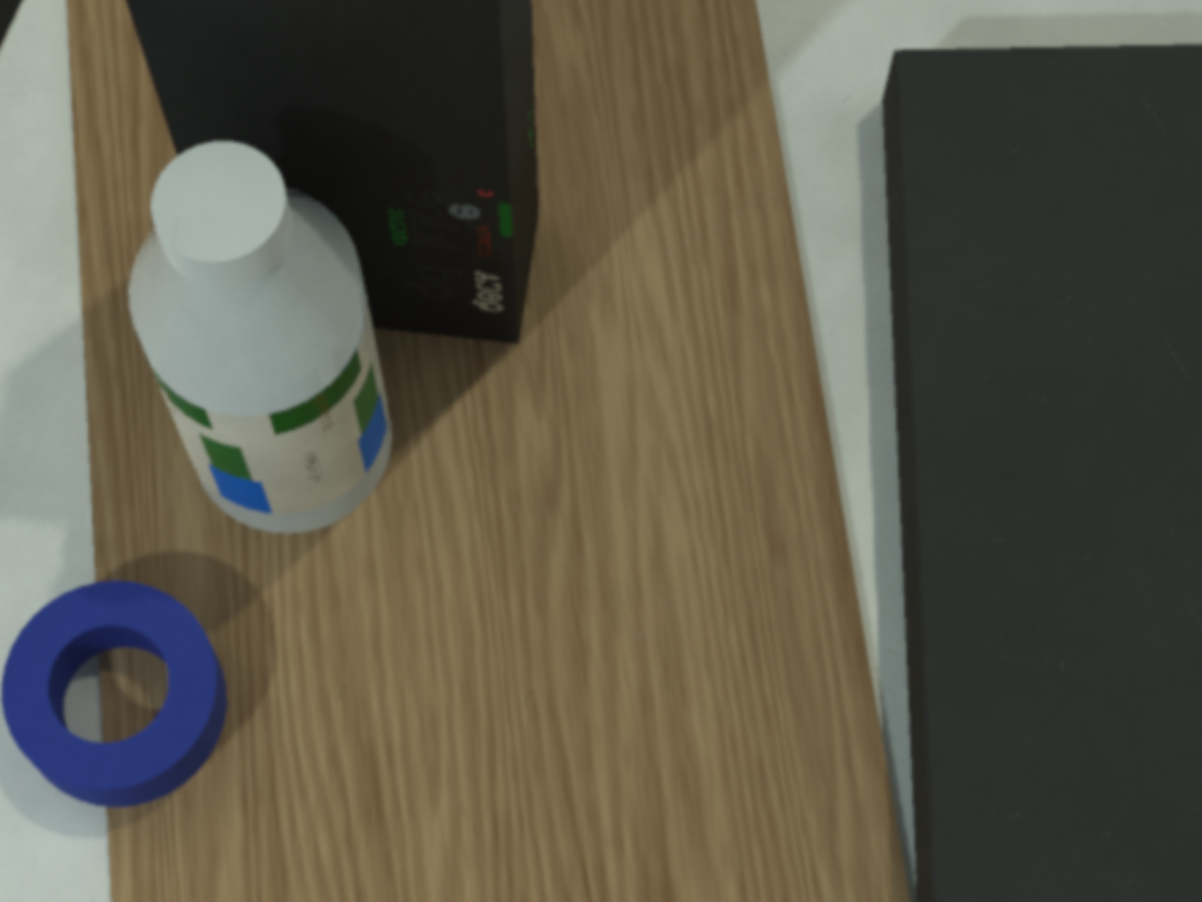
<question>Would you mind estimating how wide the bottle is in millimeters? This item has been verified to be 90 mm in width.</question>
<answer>90</answer>
